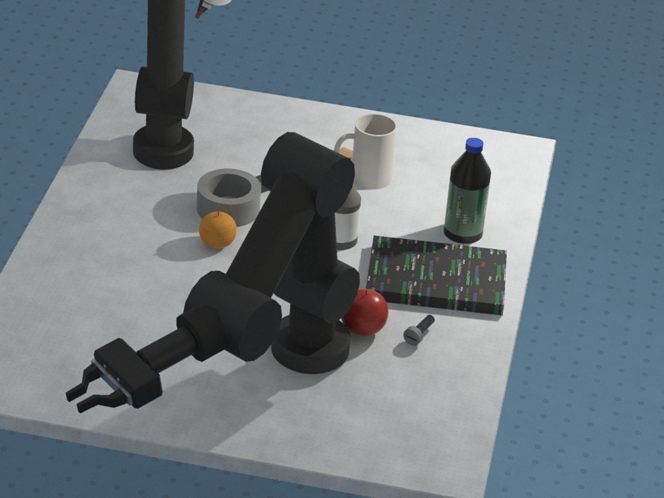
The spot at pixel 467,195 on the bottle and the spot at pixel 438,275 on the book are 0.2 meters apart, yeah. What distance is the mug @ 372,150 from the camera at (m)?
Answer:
The depth is 4.58 meters.
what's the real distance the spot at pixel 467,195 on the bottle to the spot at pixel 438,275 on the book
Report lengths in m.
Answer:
I get 0.2 meters.
